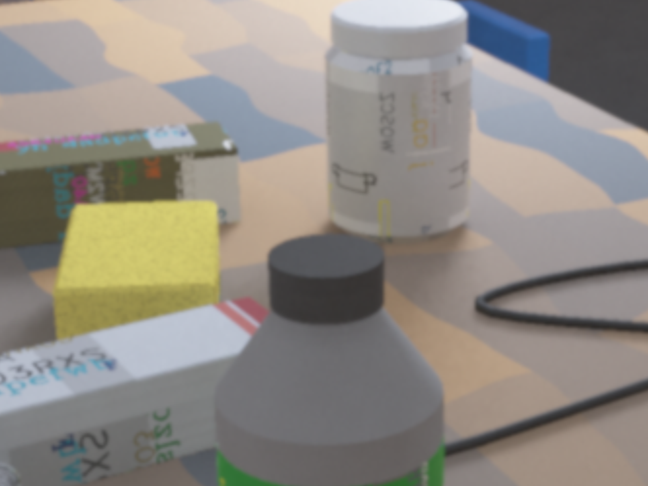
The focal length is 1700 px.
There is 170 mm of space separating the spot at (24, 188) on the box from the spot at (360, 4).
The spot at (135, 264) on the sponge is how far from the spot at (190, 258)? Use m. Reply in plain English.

Straight line: 0.021 m.

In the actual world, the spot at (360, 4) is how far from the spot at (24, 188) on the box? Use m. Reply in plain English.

It comes to 0.17 m.

